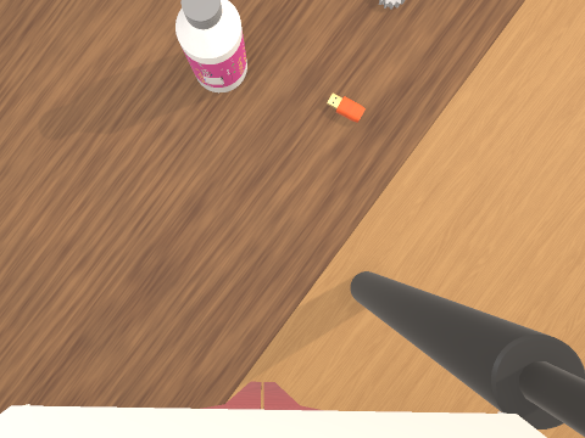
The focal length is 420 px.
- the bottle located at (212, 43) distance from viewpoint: 0.34 m
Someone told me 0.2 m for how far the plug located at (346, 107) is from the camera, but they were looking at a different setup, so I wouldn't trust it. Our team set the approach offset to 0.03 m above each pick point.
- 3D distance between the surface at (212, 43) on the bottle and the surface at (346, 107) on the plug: 0.15 m
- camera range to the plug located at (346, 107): 0.43 m
